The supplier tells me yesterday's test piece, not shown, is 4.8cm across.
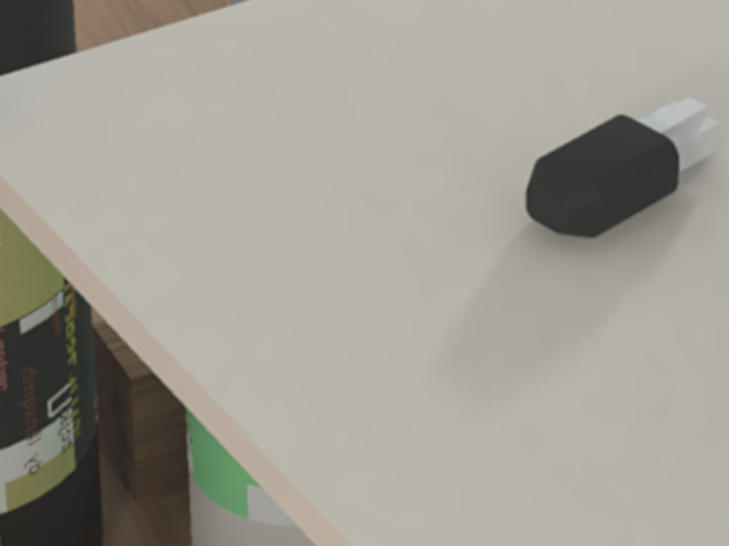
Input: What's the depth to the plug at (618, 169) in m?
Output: 0.668 m
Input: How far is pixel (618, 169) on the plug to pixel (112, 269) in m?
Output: 0.099 m
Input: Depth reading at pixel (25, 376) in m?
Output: 0.875 m
